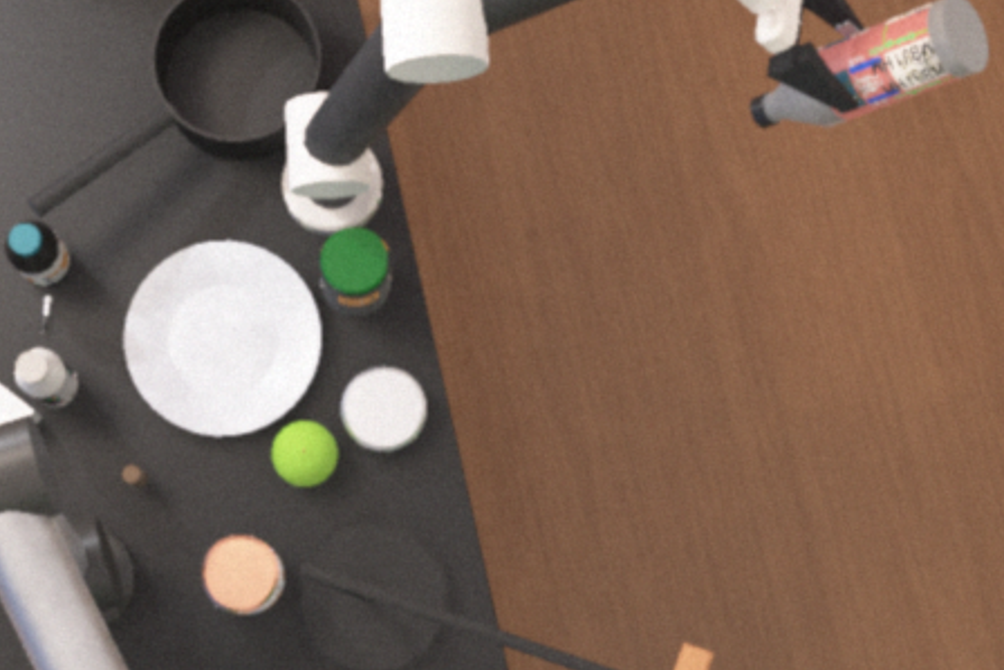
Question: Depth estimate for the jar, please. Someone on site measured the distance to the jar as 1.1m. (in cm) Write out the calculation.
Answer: Depth ≈ 110.0 cm (as stated)
No estimate is needed, so the answer is 110.0 cm.
